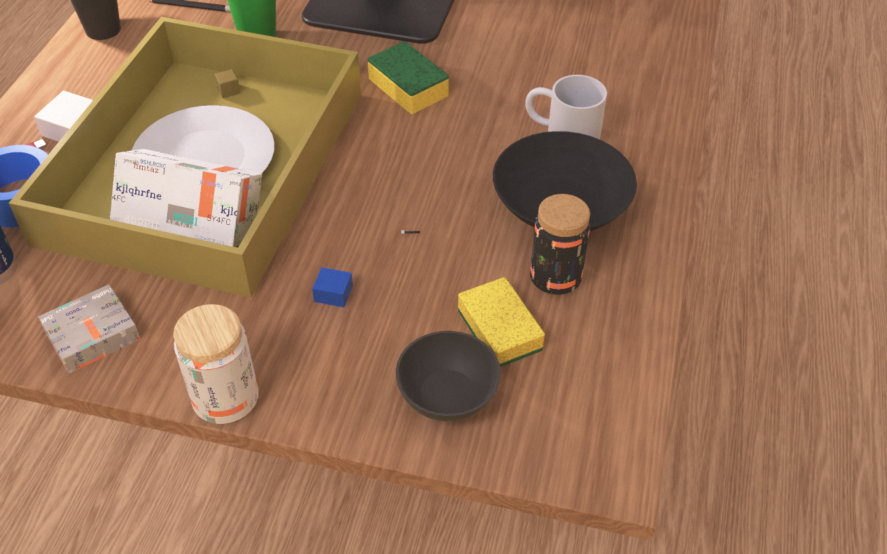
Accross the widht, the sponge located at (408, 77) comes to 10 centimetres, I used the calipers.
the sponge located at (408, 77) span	14.6 centimetres
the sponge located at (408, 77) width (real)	10 centimetres
